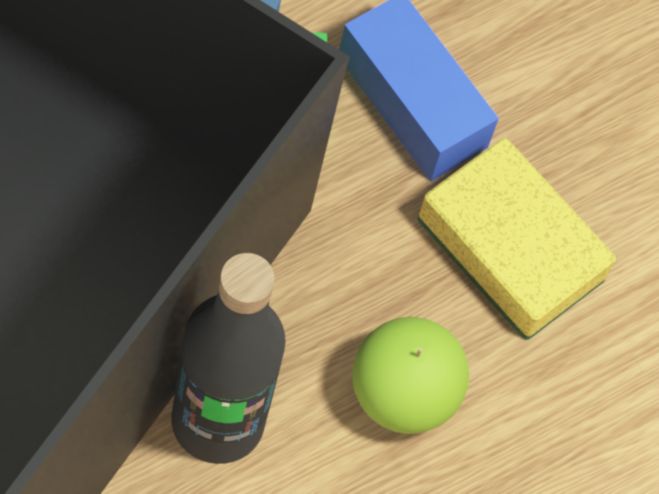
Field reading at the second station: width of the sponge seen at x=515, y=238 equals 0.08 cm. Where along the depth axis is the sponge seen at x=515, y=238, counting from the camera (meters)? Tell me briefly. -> Around 1.78m.
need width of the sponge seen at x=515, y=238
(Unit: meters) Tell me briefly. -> Roughly 0.08m. The 0.08 cm figure must have the wrong number or unit.
